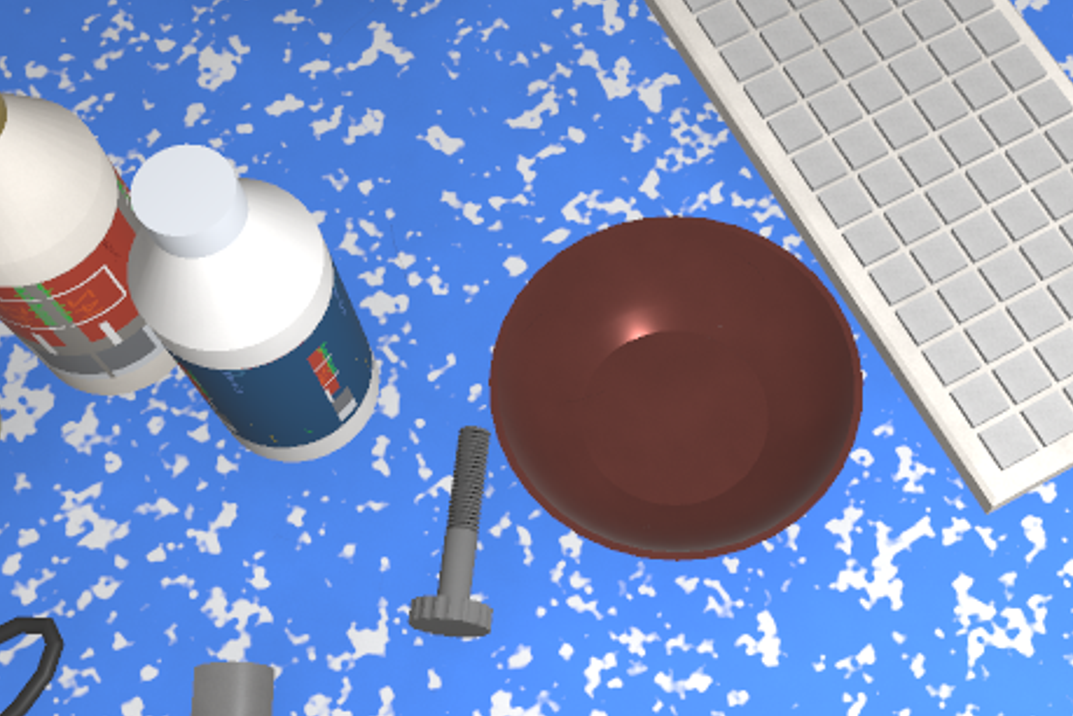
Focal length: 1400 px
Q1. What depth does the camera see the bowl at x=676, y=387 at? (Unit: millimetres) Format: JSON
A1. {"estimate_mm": 533}

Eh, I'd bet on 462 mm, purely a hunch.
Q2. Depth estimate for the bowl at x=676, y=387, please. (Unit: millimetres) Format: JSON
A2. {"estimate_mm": 533}

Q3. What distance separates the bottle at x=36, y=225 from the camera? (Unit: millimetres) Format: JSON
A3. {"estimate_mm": 432}

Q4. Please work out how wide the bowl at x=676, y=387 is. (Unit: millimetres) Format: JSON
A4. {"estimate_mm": 132}

